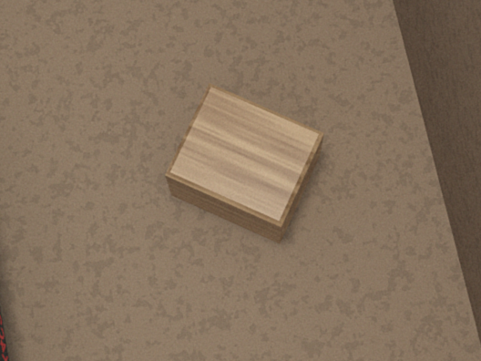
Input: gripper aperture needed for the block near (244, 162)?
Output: around 4.2 cm
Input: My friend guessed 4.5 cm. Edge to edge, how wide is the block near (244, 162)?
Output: around 4.2 cm
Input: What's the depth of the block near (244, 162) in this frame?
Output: around 41.9 cm
